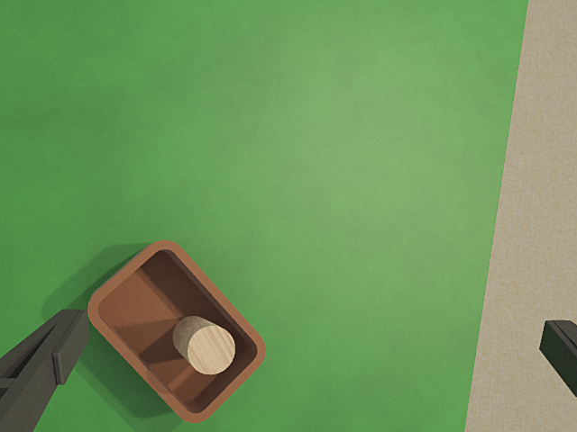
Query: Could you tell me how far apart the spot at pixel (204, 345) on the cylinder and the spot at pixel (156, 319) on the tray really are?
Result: around 0.065 metres
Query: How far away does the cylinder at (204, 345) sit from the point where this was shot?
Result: around 0.301 metres
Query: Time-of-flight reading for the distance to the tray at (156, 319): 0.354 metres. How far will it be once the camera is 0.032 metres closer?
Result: 0.322 metres
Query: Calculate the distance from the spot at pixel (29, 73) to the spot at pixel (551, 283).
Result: around 1.395 metres
